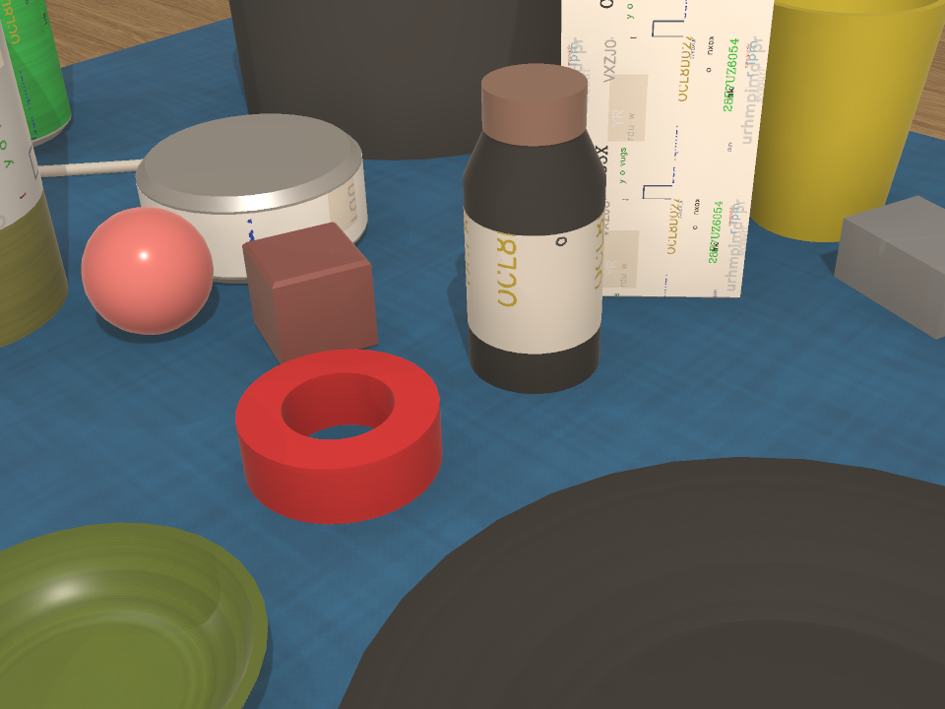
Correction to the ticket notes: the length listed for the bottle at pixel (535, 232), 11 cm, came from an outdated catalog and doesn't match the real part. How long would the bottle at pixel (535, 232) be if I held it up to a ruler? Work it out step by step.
Distance ≈ 34.3 cm
Edges: (534, 64), (534, 393)
Apparent size = 393 − 64 = 329 px
Focal length ≈ 1150 px
Real size = distance × apparent size / focal length = 34.3 × 329 / 1150 = 9.8 cm
